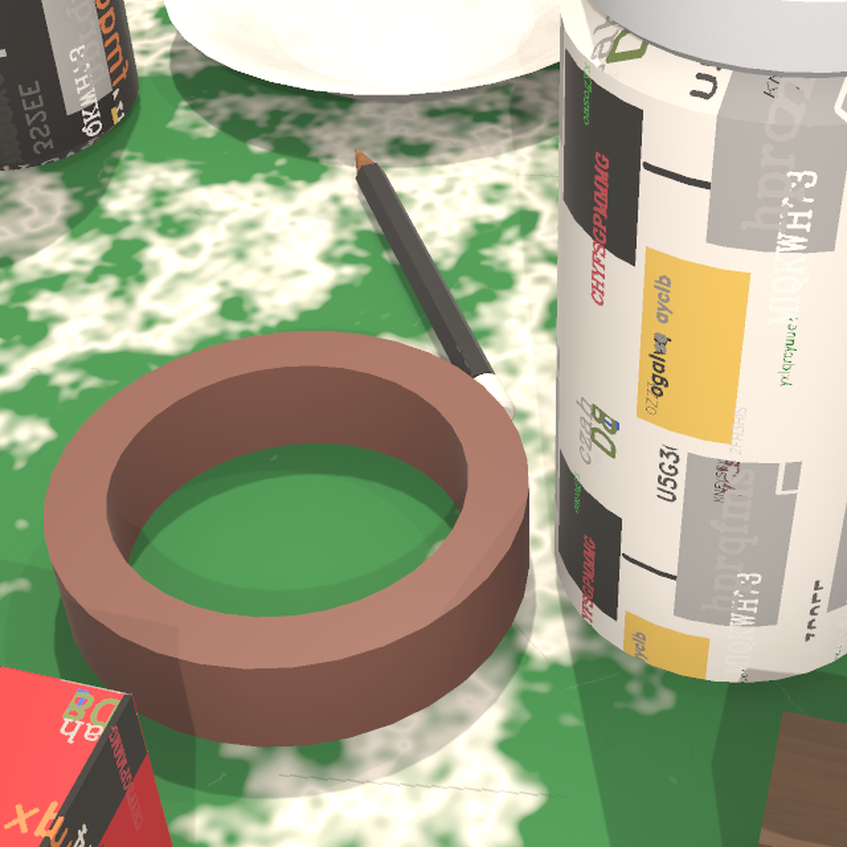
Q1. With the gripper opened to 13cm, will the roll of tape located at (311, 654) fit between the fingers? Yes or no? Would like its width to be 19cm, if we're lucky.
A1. yes

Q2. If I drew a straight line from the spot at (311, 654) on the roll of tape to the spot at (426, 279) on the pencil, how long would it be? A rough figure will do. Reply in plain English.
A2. Around 14cm, point to point.

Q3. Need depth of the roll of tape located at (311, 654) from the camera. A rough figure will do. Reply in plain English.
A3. Depth: 30cm.

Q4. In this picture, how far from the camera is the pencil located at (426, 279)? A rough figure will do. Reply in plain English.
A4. Roughly 41cm from the viewpoint.

